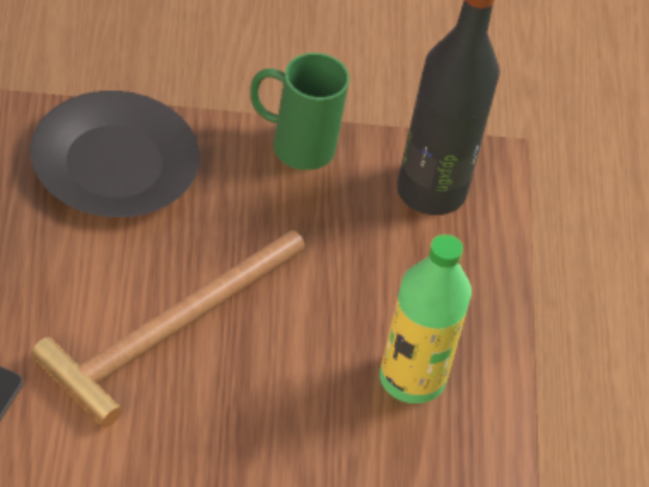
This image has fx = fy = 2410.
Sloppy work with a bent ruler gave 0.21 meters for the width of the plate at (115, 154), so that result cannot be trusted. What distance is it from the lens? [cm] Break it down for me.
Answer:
Actual size ≈ 17.9 cm
Endpoints: (31, 153), (198, 153)
Size in the image = 198 - 31 = 167 px
Distance = focal length × actual size / size in the image = 2410 × 17.9 / 167 = 258.3 cm
